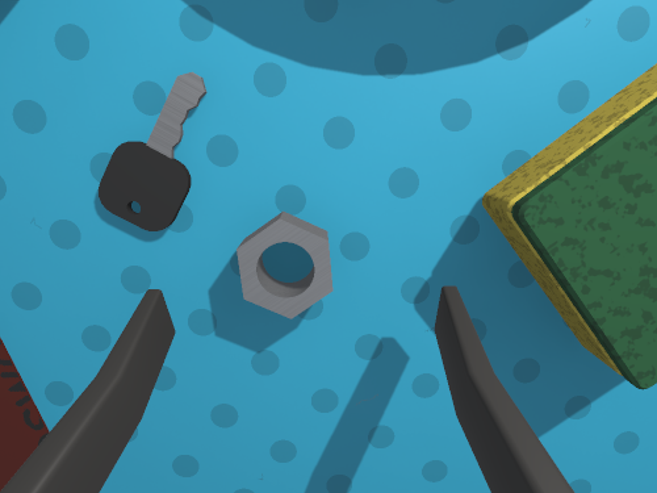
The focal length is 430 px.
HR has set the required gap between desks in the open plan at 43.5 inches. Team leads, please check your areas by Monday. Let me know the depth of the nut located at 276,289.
around 5.1 inches
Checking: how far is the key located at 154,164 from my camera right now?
around 4.9 inches
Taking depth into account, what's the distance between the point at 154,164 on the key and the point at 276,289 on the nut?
around 2 inches
